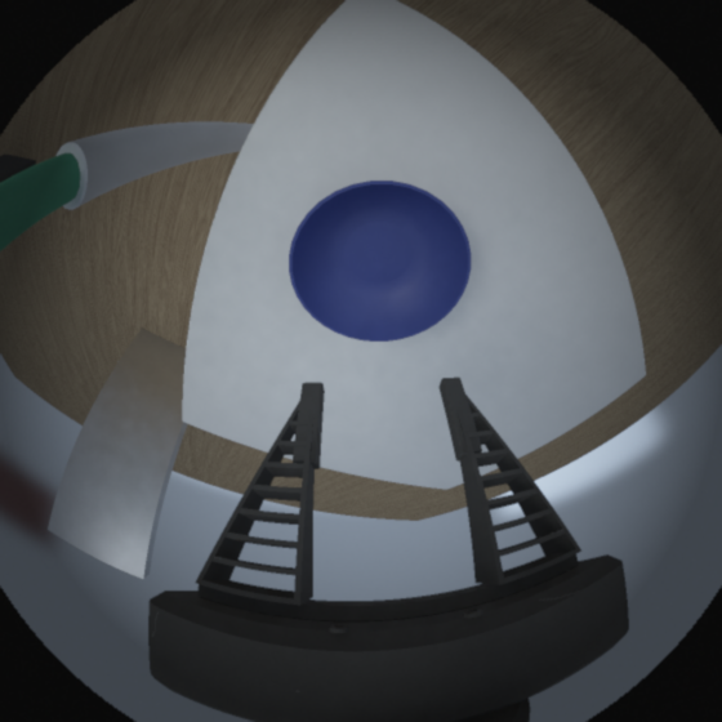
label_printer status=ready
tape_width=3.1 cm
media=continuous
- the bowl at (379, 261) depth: 25.1 cm
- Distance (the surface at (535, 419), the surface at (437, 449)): 24.5 cm
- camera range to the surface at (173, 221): 74.9 cm
